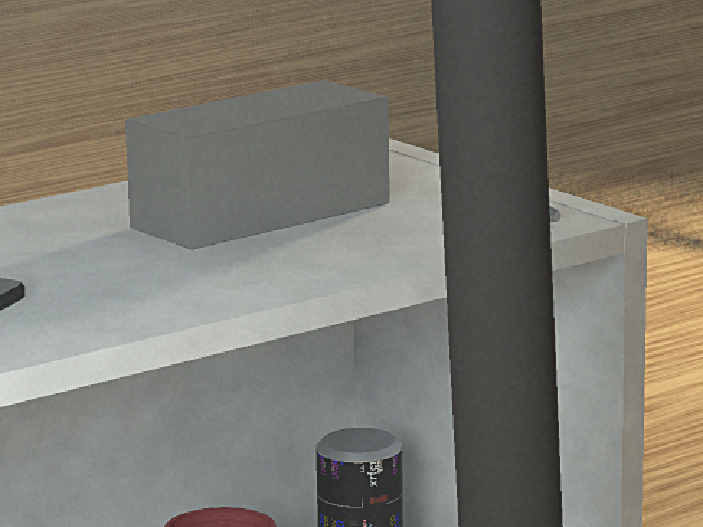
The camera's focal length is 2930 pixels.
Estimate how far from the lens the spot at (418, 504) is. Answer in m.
1.89 meters
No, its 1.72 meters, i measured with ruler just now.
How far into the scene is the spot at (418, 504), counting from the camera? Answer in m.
1.72 meters
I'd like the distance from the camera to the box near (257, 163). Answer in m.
1.51 meters
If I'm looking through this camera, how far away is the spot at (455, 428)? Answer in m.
1.32 meters
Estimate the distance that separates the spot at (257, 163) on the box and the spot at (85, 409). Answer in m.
0.21 meters
